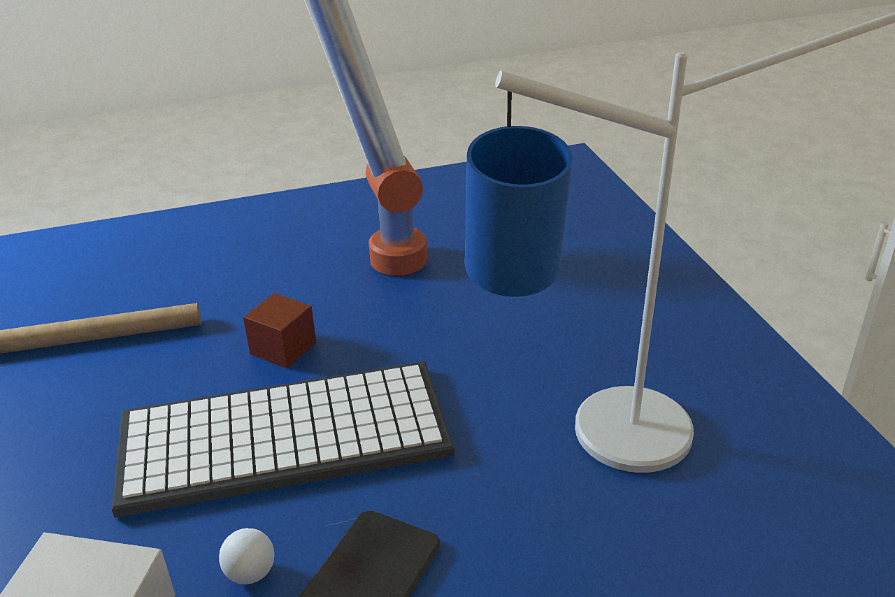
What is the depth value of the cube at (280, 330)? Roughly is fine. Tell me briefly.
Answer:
Roughly 0.91 m.
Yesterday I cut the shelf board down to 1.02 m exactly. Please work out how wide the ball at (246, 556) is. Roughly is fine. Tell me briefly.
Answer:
0.04 m
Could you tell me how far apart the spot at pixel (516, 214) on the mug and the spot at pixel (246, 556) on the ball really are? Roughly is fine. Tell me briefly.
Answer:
approx 0.33 m
